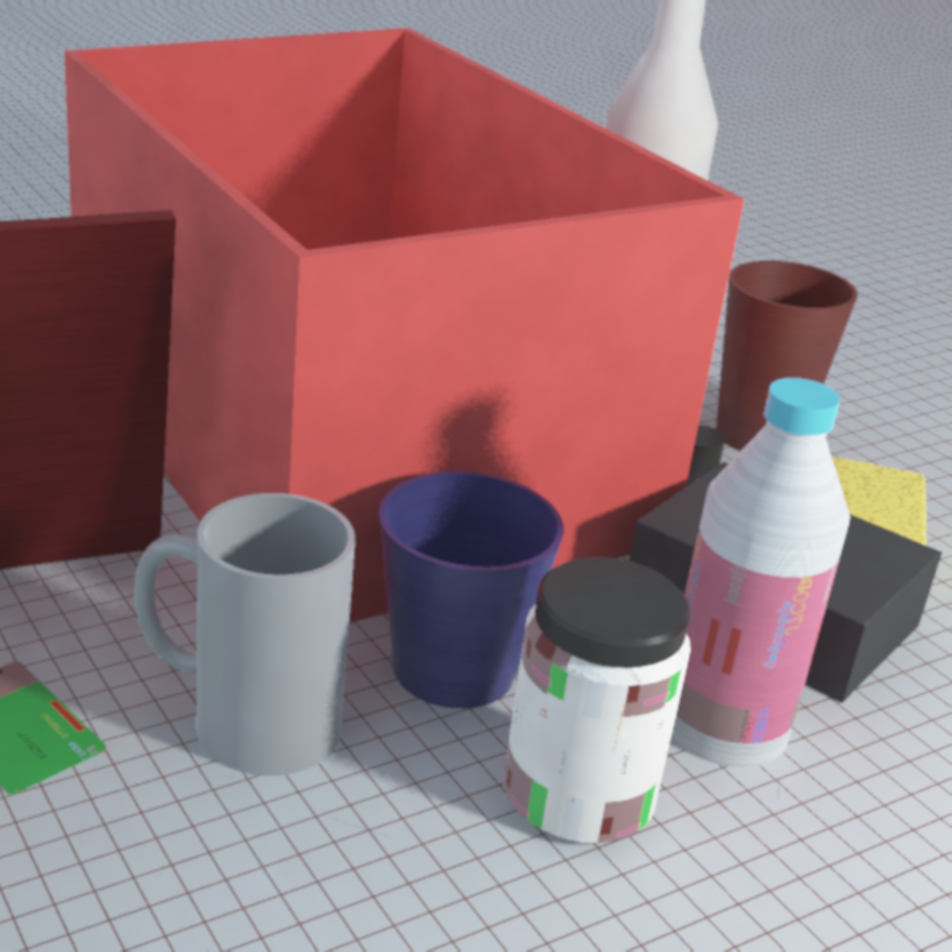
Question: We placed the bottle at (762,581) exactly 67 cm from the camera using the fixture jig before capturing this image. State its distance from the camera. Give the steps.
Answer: Depth = 67.0 cm (given)
So the depth is 67.0 cm.
